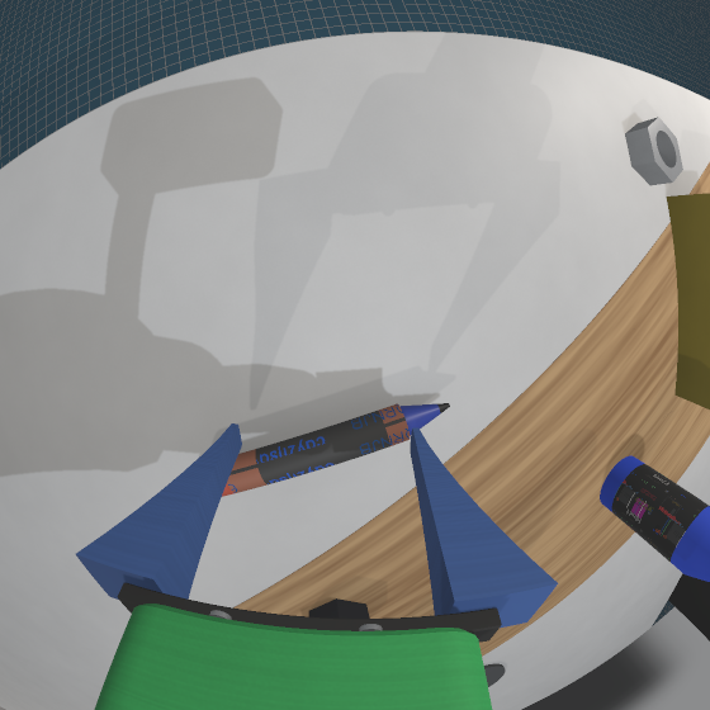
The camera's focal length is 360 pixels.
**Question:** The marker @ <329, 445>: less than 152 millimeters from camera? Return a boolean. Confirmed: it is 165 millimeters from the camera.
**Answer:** False

